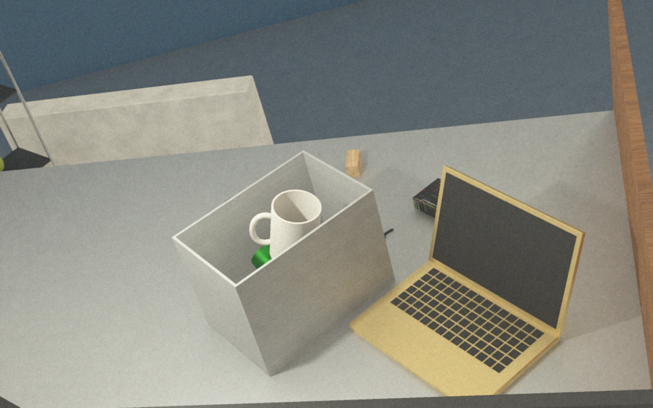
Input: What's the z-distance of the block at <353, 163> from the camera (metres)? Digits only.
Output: 2.14
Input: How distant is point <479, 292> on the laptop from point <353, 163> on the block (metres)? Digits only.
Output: 0.47
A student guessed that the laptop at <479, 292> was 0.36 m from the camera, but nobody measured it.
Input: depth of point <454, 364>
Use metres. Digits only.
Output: 1.68
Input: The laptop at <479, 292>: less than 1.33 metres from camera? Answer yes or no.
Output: No
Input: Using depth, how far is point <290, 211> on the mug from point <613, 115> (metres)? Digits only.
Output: 0.77
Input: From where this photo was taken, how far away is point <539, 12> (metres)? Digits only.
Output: 3.95
